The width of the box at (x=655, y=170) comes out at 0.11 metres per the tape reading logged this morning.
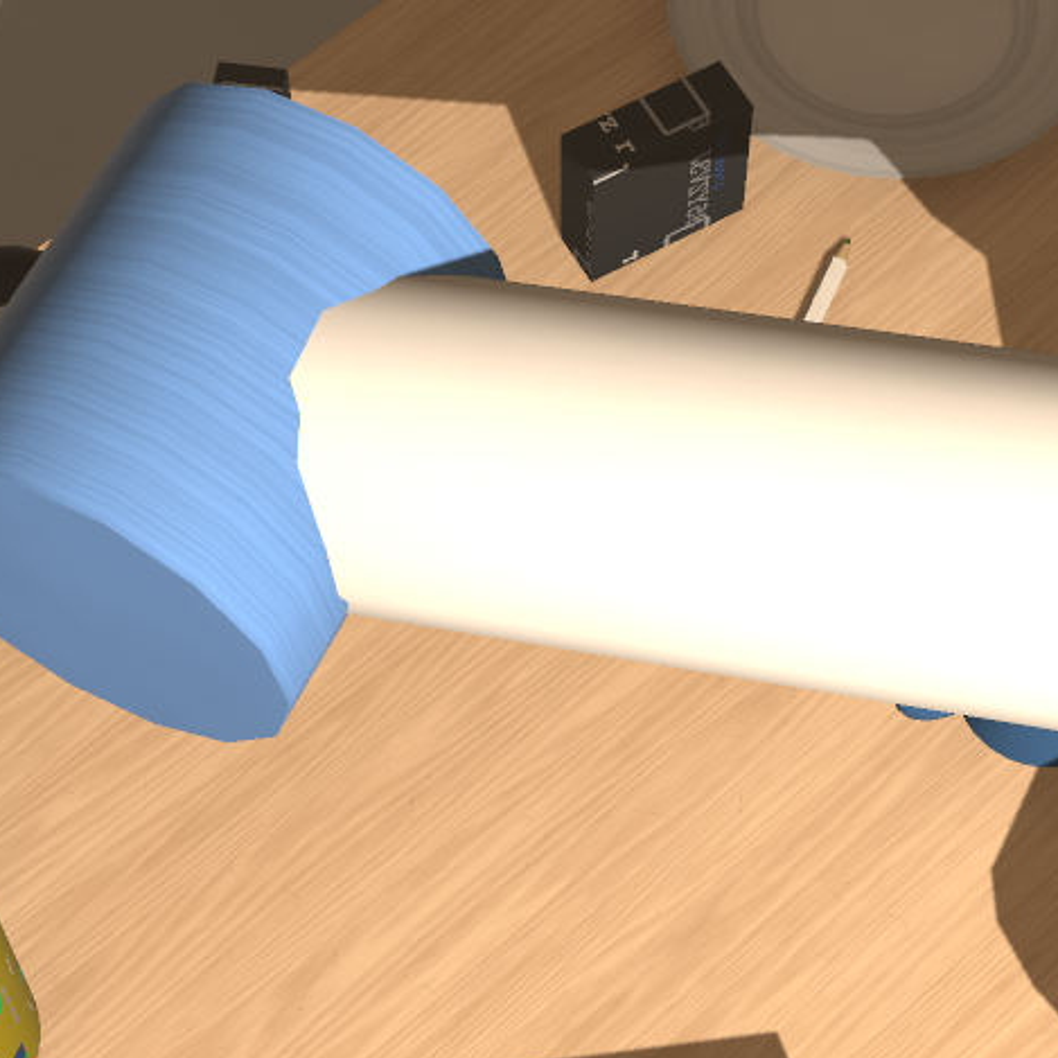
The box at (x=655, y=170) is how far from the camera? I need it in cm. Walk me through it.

True size = 11.0 cm (from the question)
Endpoints: (561, 215), (750, 124)
Size in pixels = √((750 − 561)² + (215 − 124)²) = 210 px
Focal length ≈ 3030 px
Distance = focal length × true size ÷ size in pixels = 3030 × 11.0 ÷ 210 = 158.7 cm
